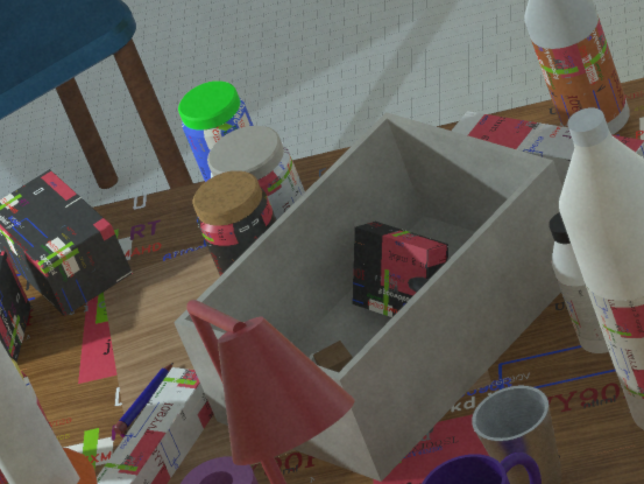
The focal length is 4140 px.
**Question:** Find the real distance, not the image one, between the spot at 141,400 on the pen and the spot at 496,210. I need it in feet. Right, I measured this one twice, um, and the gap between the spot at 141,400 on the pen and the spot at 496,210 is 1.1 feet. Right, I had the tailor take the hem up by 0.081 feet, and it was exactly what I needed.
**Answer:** 1.1 feet

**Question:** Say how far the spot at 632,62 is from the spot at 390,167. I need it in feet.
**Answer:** 4.4 feet

